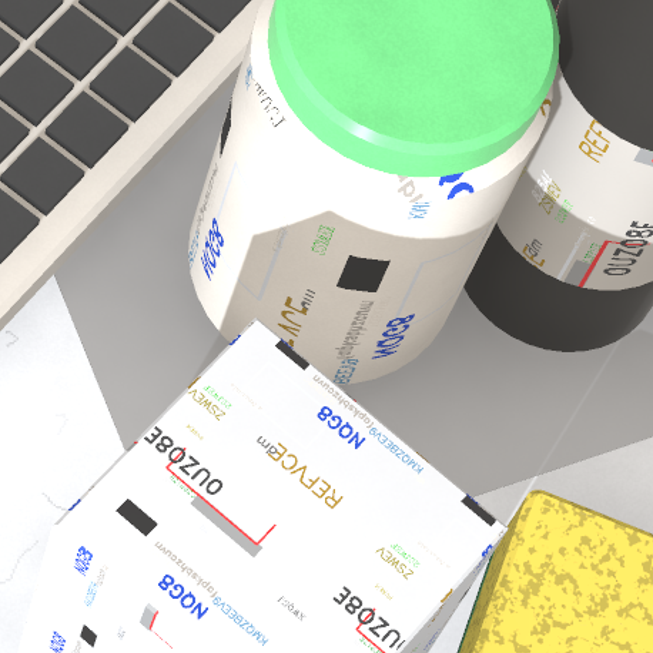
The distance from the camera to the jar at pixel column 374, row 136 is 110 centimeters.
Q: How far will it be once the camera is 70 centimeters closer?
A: It works out to 40 centimeters.
